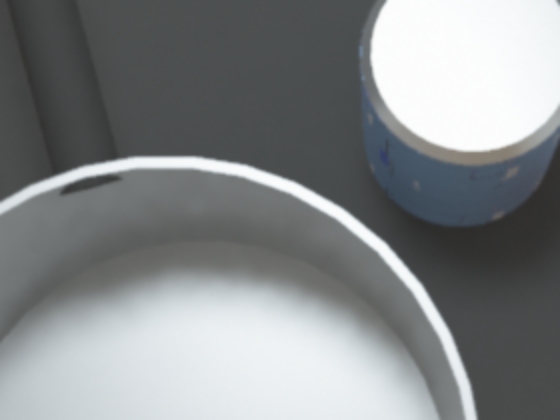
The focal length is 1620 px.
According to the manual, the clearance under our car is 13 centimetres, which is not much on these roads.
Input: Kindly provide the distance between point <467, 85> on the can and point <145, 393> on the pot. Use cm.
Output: 18.2
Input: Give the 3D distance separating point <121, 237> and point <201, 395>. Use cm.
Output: 6.8
